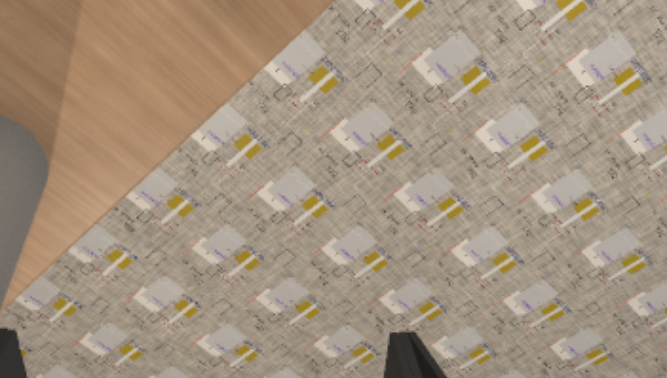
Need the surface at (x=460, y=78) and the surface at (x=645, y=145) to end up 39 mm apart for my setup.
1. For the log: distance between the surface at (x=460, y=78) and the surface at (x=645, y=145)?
Roughly 395 mm.
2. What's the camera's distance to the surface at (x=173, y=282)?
Roughly 1202 mm.
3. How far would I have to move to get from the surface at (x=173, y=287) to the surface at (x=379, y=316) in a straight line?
Roughly 466 mm.
